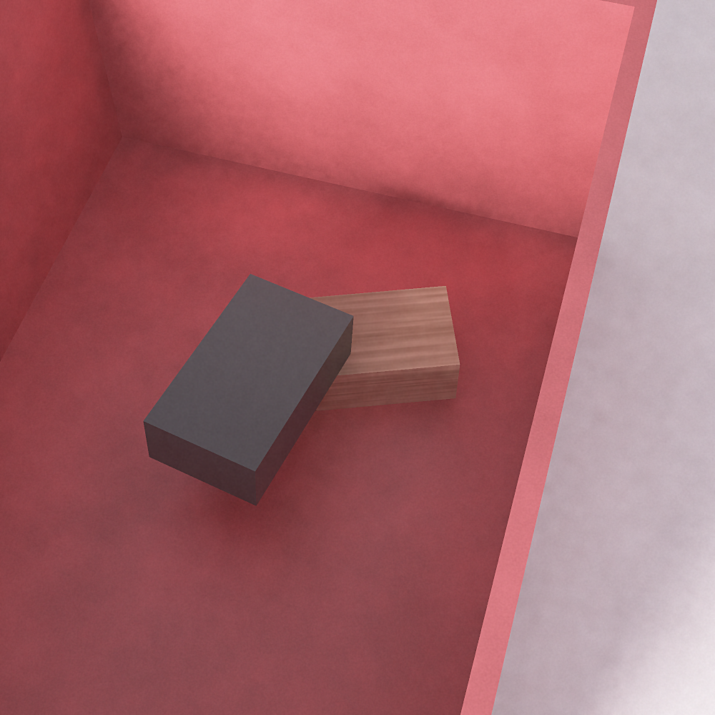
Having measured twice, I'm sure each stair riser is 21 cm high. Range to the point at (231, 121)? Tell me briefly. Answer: Roughly 68.1 cm.
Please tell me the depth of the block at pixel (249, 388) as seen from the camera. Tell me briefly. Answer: It's about 54.3 cm away.
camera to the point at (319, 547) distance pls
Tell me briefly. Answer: Close to 57.4 cm.
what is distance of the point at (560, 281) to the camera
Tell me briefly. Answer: About 66.1 cm from the camera.
